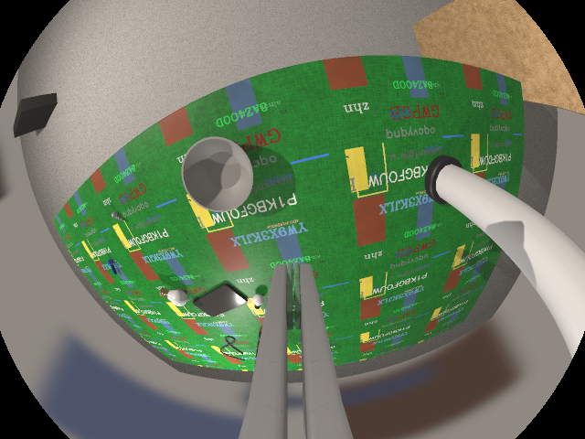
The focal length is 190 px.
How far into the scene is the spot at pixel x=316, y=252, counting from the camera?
Approximately 357 millimeters.
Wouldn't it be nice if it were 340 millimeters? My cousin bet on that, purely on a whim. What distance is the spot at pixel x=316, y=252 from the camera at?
Approximately 357 millimeters.
